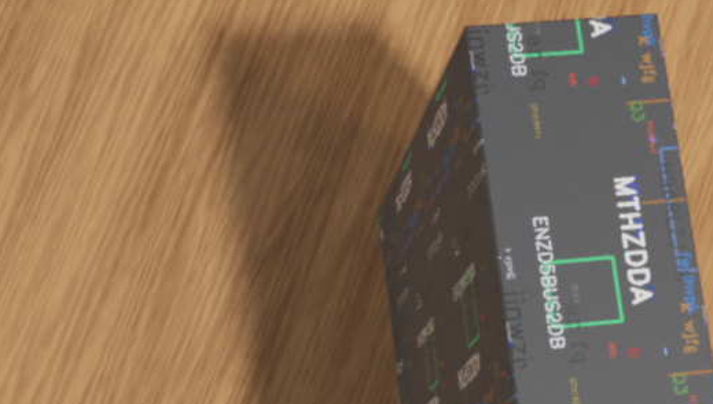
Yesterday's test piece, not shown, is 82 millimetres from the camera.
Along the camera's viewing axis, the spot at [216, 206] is 749 millimetres out.
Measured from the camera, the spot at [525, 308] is 528 millimetres away.
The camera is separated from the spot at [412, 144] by 658 millimetres.
